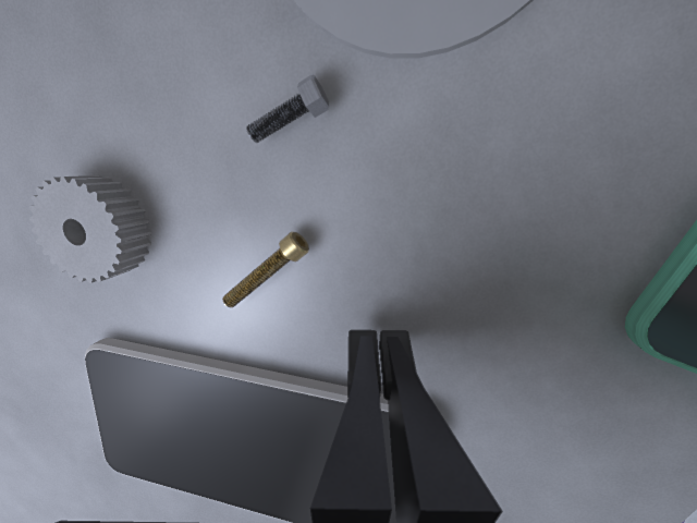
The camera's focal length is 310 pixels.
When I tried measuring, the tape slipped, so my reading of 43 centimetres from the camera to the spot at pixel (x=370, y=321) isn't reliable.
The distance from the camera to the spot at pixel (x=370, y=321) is 12 centimetres.
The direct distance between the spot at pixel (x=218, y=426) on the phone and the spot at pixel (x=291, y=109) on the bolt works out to 13 centimetres.
